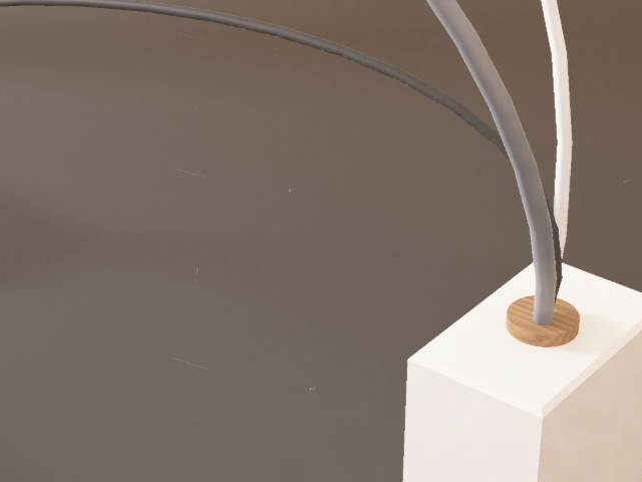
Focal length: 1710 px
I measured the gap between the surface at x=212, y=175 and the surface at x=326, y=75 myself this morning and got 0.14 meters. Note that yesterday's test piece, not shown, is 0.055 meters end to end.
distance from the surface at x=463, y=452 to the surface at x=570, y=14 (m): 0.566
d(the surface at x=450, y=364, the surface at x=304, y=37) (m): 0.131
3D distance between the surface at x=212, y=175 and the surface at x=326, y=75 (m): 0.14
